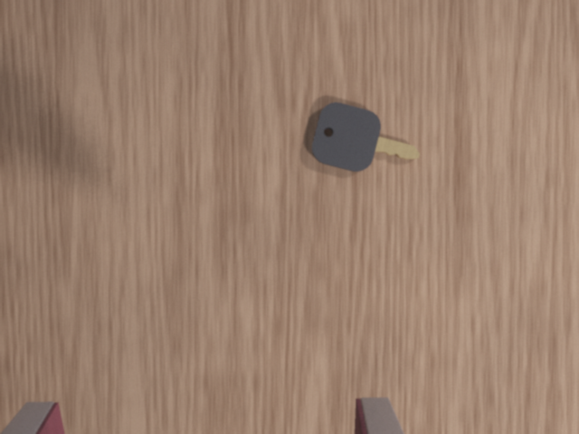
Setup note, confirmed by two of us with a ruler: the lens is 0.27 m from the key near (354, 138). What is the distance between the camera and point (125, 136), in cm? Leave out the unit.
27
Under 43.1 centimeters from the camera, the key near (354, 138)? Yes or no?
Yes.
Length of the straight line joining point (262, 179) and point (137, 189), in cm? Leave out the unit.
6.5
